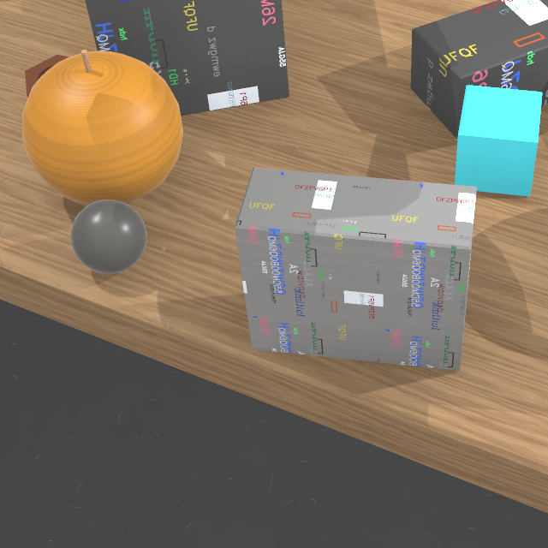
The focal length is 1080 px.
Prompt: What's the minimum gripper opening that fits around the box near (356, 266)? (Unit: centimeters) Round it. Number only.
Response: 8

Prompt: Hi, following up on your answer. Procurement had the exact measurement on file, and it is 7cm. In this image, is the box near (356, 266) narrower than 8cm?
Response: Yes.

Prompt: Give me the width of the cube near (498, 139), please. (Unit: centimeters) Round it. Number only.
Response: 3

